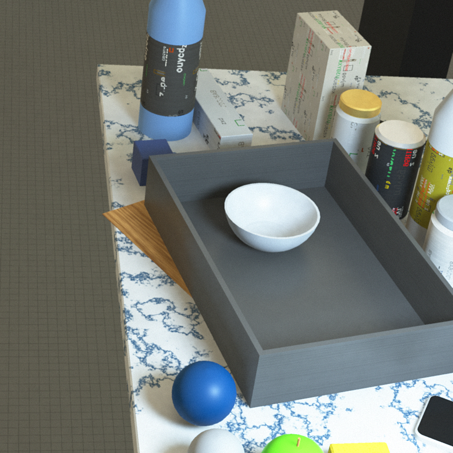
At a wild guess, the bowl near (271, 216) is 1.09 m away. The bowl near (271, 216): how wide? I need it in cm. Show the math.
Depth ≈ 150.2 cm
Edges: (226, 217), (319, 217)
Span in the image = 319 - 226 = 93 px
Focal length ≈ 1220 px
Real span = depth × span in the image / focal length = 150.2 × 93 / 1220 = 11.4 cm
